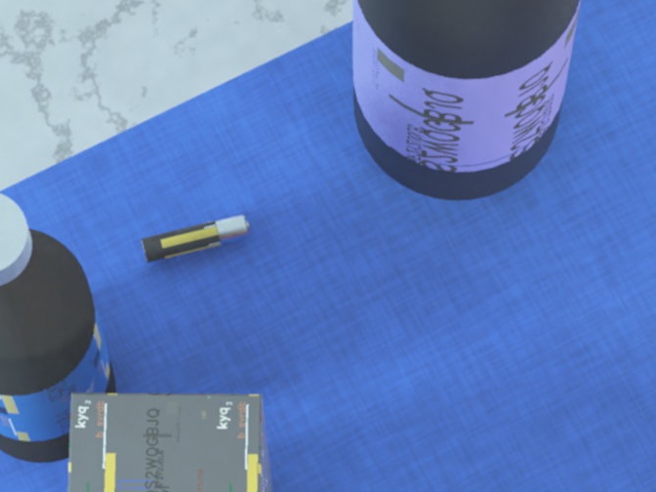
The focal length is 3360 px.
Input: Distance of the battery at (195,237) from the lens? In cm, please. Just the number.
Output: 139.9
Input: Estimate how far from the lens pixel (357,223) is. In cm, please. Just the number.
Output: 141.1
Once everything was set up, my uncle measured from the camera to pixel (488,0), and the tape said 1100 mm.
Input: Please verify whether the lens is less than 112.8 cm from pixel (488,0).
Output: yes
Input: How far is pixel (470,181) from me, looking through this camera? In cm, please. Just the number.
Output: 128.5
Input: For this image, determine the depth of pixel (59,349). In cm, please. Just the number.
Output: 115.5
